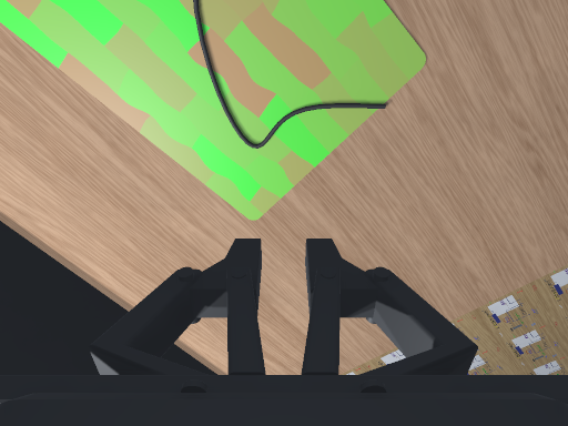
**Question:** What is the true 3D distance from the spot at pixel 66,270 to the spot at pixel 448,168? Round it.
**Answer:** 61cm.

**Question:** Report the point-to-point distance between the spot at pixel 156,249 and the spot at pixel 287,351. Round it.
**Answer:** 27cm.

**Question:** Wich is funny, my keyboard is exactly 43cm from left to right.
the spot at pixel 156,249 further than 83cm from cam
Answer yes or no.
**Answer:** No.

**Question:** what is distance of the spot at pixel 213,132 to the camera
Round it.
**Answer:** 40cm.

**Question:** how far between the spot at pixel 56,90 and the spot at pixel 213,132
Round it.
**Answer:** 17cm.

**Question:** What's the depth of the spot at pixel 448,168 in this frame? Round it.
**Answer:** 42cm.

